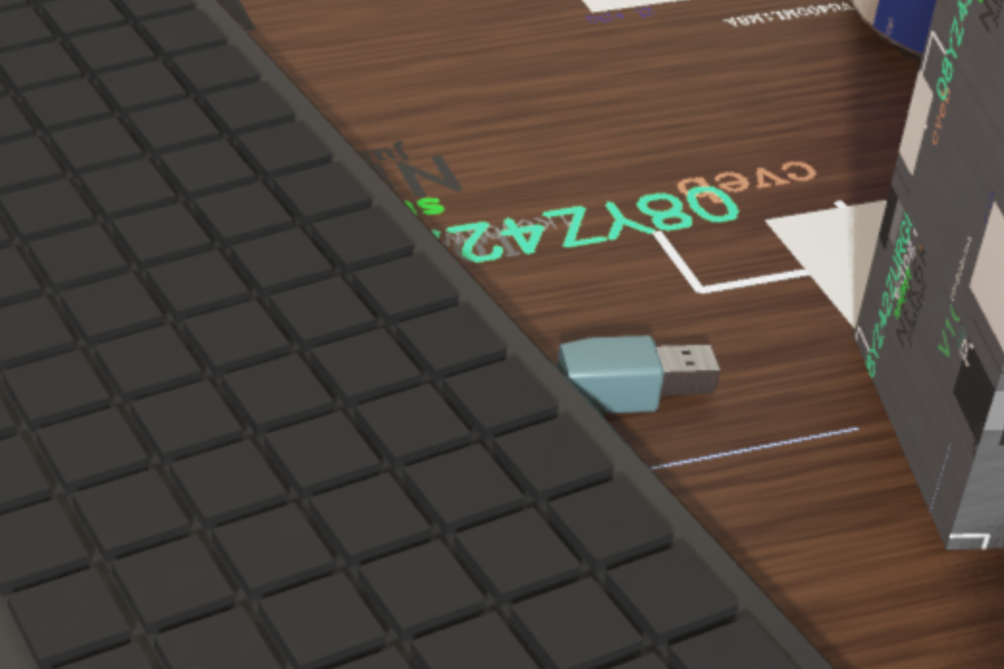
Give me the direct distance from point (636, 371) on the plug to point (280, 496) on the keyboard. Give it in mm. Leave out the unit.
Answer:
83
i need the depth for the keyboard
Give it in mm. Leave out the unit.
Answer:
350
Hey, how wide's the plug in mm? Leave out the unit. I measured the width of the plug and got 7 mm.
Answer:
7
